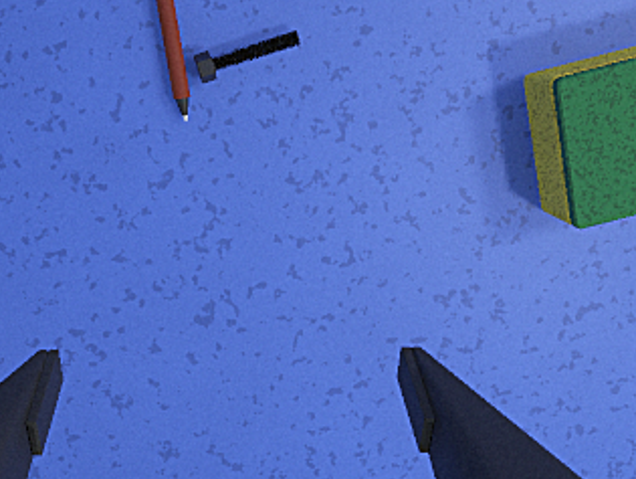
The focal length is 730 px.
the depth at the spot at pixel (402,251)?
The spot at pixel (402,251) has a depth from the camera of 0.396 m.
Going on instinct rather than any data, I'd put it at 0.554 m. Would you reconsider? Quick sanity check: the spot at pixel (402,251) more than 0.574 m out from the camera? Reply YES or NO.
NO
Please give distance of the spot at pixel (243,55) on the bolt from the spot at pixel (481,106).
The direct distance between the spot at pixel (243,55) on the bolt and the spot at pixel (481,106) works out to 0.126 m.
